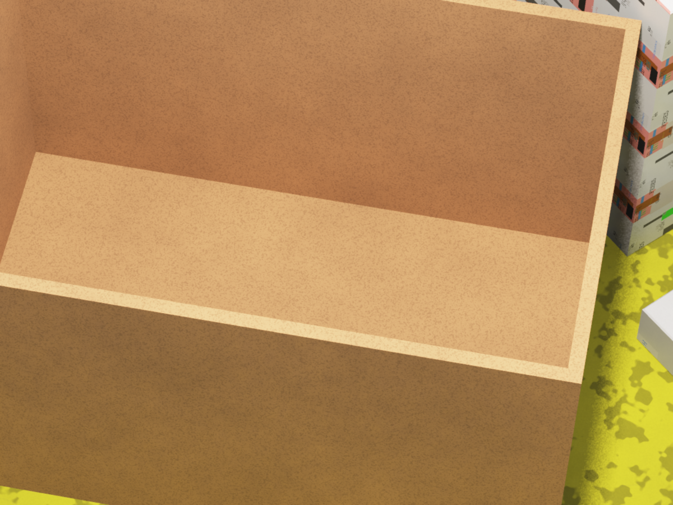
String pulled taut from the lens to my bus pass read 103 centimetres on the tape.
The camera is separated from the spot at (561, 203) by 139 centimetres.
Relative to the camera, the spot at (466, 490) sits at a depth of 125 centimetres.
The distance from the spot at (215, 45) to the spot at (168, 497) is 22 centimetres.
